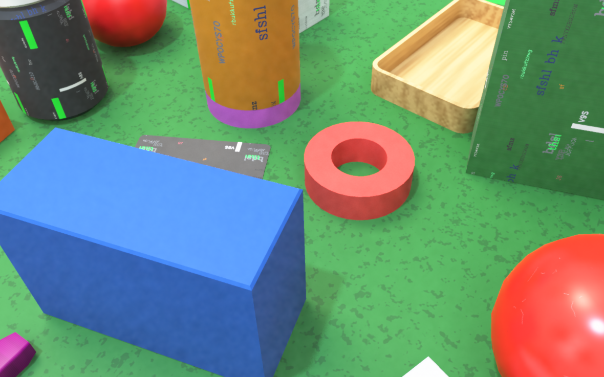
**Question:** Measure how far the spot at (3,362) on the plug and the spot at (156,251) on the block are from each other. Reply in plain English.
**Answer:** About 105 mm apart.

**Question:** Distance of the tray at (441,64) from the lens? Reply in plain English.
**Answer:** The tray at (441,64) sits about 416 mm away.

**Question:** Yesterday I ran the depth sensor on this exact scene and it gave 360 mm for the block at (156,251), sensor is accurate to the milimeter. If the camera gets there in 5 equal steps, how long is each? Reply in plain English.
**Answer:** That would be 72 mm.

